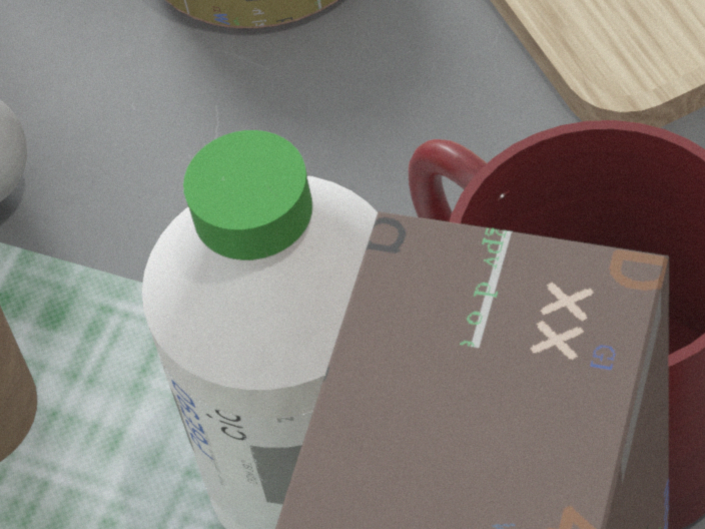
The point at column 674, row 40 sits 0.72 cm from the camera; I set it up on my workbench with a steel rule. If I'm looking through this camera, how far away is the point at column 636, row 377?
0.419 m

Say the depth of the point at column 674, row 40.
I think there's been a mix-up: it looks like 0.718 m, not 0.72 cm.

